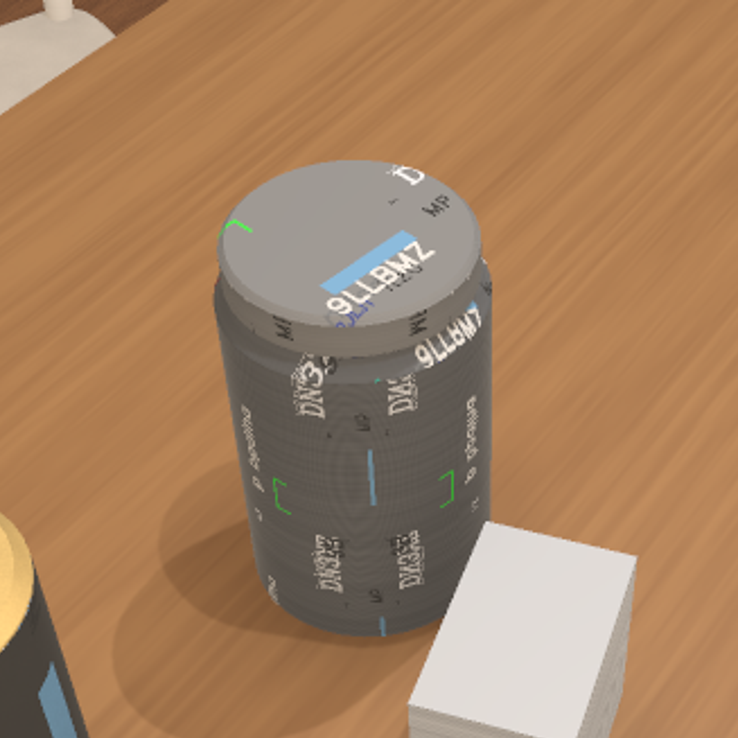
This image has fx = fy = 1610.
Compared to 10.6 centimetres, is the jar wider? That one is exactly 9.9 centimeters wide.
nope
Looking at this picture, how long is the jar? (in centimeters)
19.3 centimetres
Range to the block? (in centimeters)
55.8 centimetres
